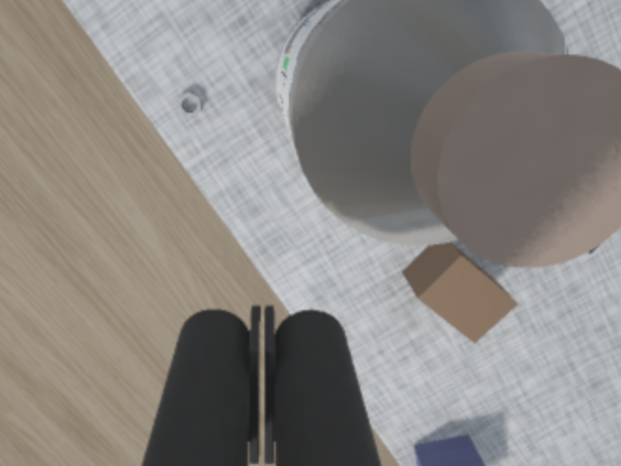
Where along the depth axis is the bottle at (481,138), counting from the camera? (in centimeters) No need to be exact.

7

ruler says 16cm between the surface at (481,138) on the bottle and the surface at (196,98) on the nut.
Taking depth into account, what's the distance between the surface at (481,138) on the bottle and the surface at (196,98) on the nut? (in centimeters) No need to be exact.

16

